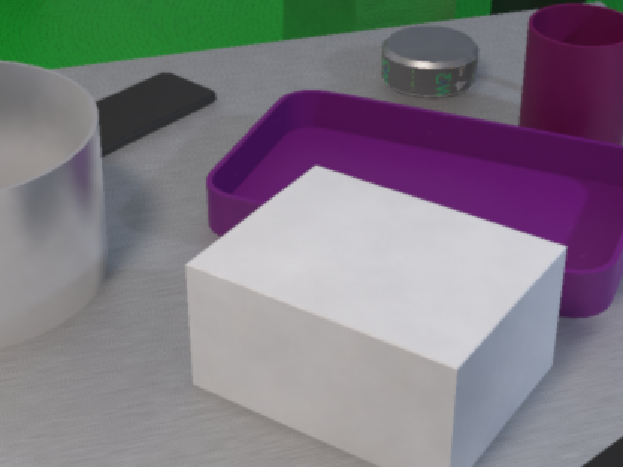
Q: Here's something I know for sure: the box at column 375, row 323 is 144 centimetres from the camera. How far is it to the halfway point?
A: 72 centimetres
